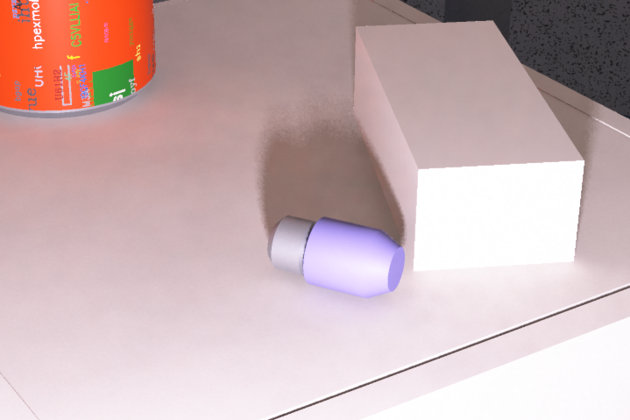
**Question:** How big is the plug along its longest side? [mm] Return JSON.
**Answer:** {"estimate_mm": 41}

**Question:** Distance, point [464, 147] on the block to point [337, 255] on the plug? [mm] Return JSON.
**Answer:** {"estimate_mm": 54}

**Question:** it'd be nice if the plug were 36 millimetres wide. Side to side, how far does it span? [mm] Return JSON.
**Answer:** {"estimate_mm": 20}

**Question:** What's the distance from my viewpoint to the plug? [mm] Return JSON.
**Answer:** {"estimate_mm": 452}

